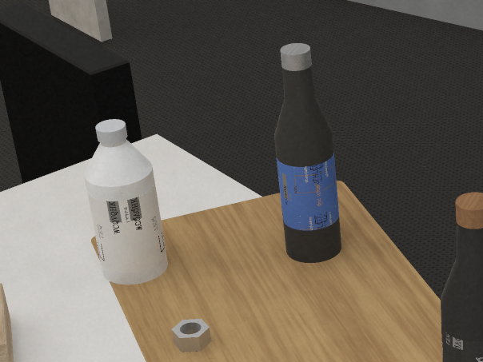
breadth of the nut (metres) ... 0.035
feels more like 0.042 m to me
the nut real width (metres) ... 0.035
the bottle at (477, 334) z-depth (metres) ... 1.173
